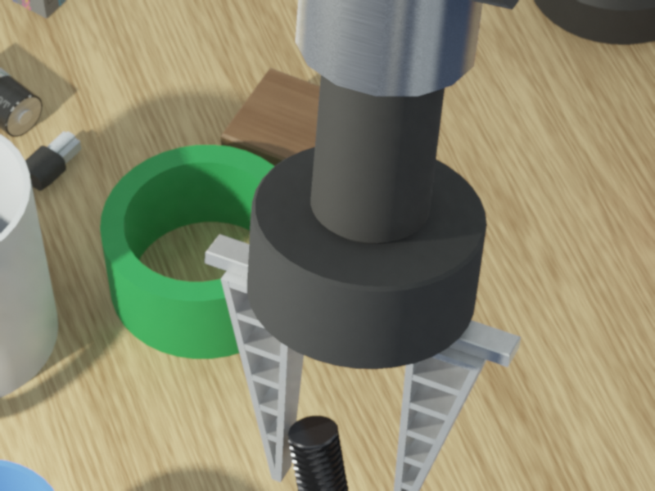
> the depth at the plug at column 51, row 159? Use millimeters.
1252 mm
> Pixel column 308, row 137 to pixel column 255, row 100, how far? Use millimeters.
38 mm
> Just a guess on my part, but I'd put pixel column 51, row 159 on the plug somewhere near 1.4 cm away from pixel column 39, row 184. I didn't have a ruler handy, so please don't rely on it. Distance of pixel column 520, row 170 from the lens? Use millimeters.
1254 mm
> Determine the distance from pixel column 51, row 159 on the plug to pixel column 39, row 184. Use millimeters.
15 mm
